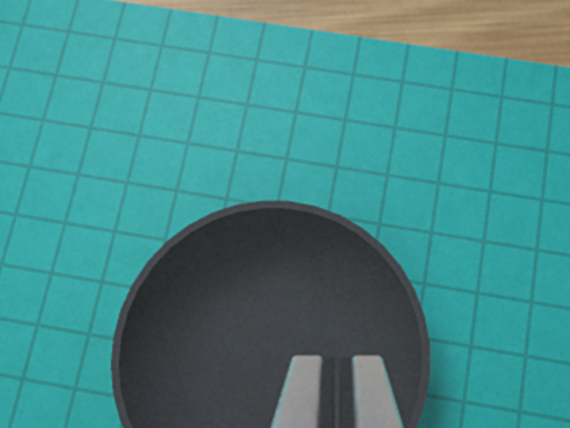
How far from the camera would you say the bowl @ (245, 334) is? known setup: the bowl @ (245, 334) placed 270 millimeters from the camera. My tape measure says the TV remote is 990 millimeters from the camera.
The camera sees the bowl @ (245, 334) at a depth of 270 millimeters.
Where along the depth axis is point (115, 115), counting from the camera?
The distance from the camera to point (115, 115) is 306 millimeters.
